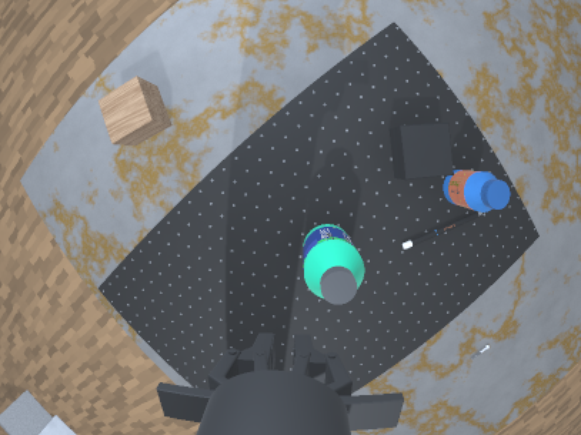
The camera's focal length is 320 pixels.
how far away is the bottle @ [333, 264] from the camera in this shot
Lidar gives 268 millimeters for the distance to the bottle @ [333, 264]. 268 millimeters
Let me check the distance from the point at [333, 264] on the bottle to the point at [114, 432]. 2157 millimeters
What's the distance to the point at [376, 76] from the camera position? 342 millimeters
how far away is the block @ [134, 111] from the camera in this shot 304 millimeters
